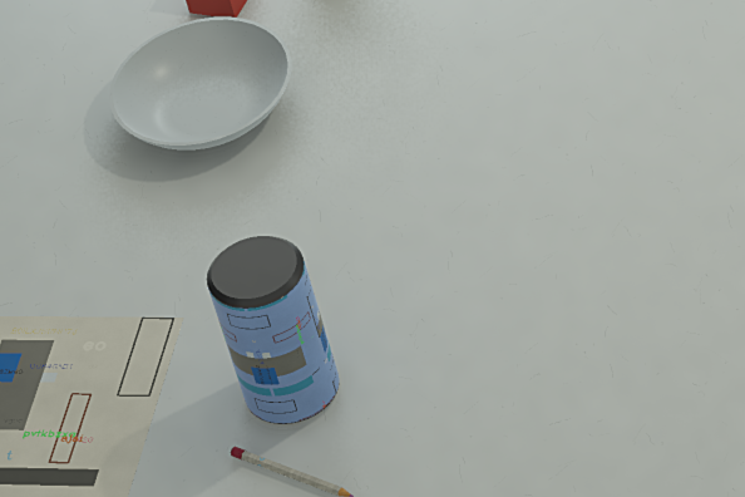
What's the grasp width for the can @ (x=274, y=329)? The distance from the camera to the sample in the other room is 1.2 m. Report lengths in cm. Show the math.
Distance from the camera ≈ 252.5 cm
Endpoints: (227, 344), (320, 314)
Span in the image = √((320 - 227)² + (344 - 314)²) = 98 px
Focal length ≈ 3810 px
True span = distance from the camera × span in the image / focal length = 252.5 × 98 / 3810 = 6.5 cm
